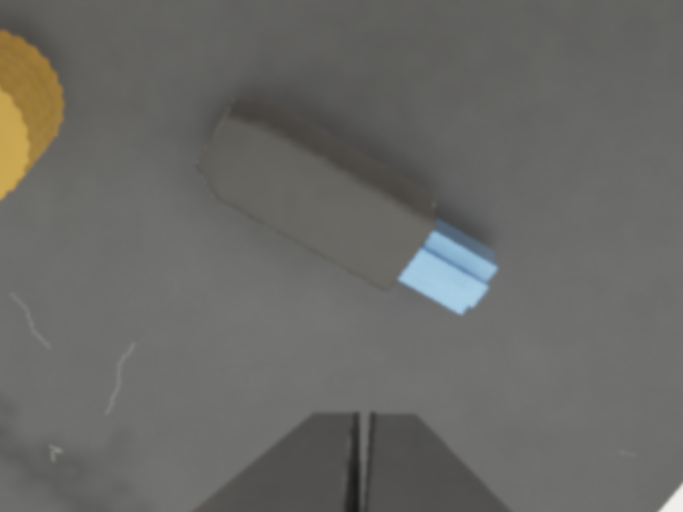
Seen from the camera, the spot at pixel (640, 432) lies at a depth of 208 mm.
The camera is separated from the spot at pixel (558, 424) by 208 mm.
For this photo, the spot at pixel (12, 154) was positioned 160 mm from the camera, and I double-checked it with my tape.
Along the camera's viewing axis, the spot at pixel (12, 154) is 160 mm out.
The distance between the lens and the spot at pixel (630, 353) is 197 mm.
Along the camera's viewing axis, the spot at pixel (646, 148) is 177 mm out.
